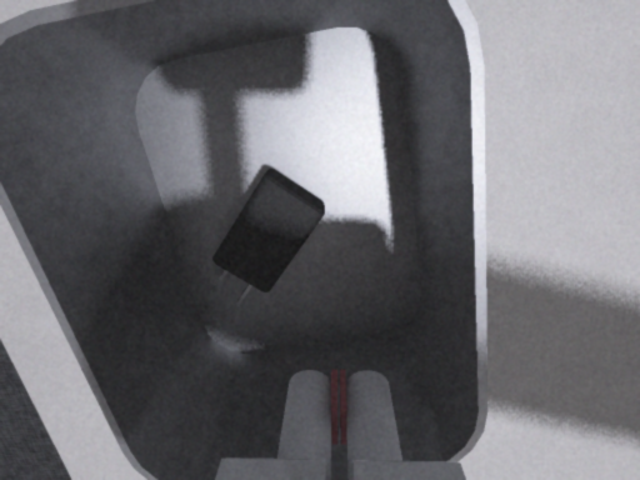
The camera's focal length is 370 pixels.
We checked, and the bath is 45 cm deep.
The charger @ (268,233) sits 15.1 cm from the camera.
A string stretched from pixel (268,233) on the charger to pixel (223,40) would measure 7.1 cm.
